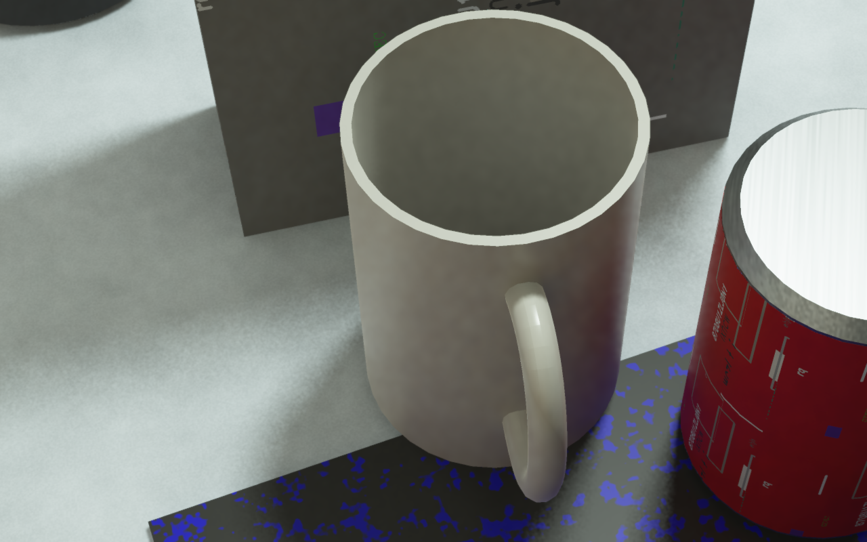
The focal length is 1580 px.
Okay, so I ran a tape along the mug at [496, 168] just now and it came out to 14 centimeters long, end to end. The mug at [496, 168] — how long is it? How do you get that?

Physical span ~ 14.0 cm (your figure)
There's nothing to calculate: the length is 14.0 cm.
